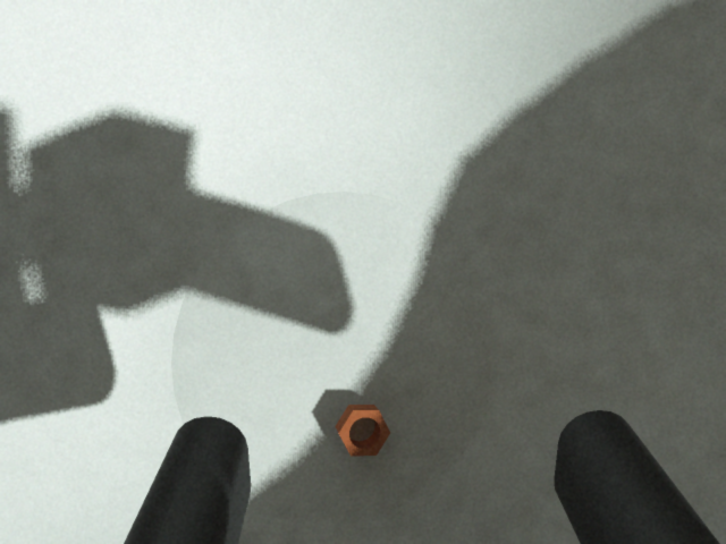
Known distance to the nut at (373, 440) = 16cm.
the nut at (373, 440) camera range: 16cm.
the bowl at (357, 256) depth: 16.1cm.
